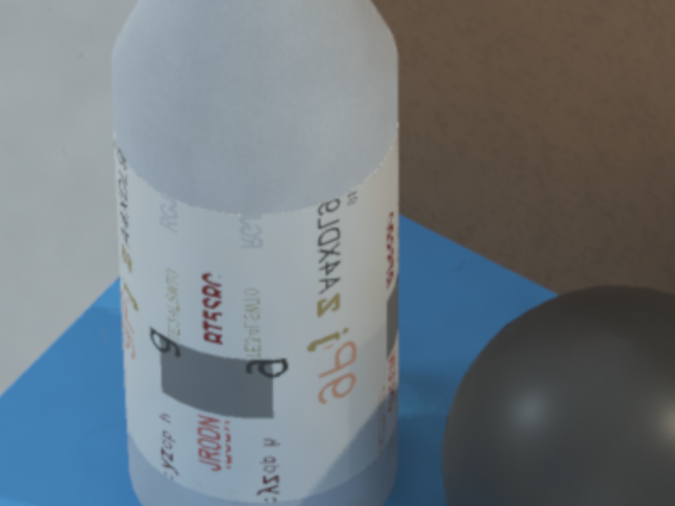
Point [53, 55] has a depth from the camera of 94.8 inches.
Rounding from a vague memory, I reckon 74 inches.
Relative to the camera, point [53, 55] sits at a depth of 94.8 inches.
